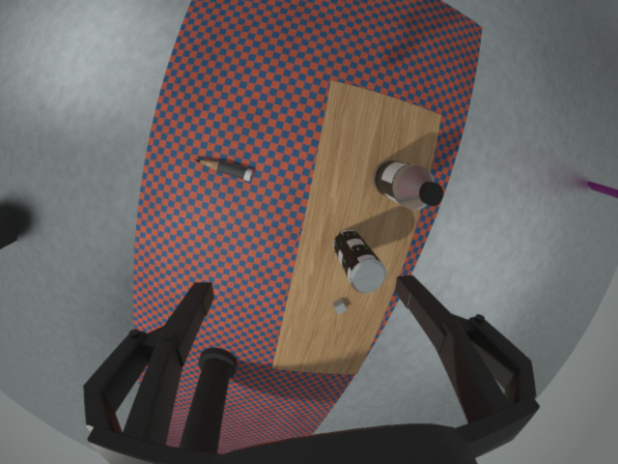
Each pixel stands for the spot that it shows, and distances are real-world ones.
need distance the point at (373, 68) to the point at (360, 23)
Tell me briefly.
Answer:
It's about 8.7 cm.
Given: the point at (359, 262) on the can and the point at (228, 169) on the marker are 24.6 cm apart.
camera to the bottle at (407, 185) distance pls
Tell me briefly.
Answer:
The depth is 33.7 cm.
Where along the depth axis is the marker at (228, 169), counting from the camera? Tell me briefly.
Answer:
It's 40.7 cm away.
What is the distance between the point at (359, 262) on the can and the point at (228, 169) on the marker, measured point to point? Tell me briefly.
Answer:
Straight line: 24.6 cm.
